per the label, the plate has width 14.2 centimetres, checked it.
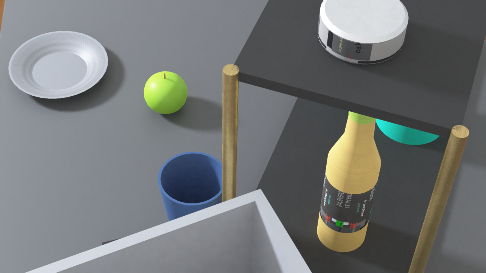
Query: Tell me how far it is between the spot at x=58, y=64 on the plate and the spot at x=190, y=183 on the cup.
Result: 33.5 centimetres
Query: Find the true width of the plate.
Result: 14.2 centimetres
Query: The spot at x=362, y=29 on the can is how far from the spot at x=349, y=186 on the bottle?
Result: 21.4 centimetres
